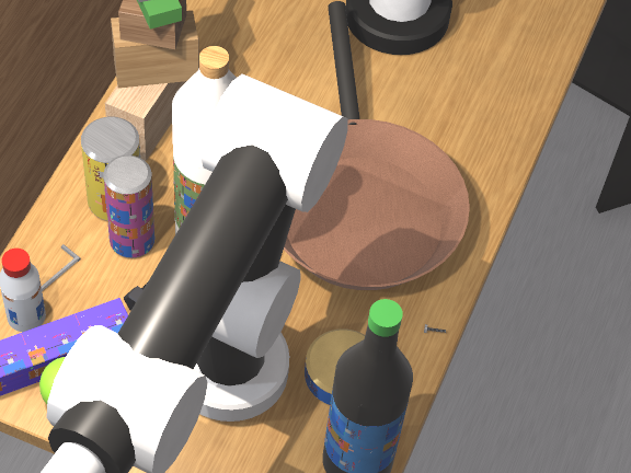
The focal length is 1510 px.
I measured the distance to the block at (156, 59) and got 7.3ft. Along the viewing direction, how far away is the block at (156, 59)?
7.3ft

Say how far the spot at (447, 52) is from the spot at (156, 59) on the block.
~1.7ft

